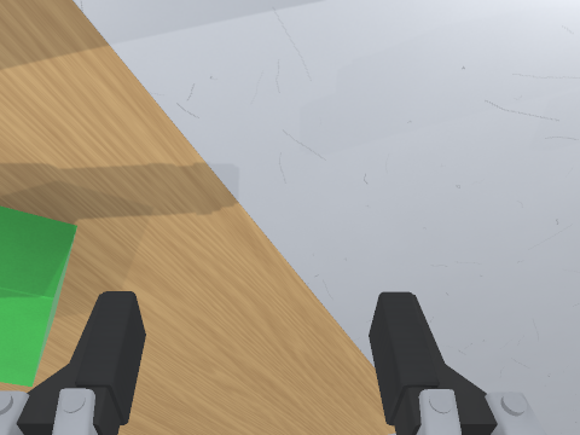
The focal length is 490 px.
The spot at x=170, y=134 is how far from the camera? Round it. 6 inches
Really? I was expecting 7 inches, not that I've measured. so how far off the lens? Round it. 6 inches
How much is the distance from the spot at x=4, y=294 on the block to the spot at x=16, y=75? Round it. 3 inches
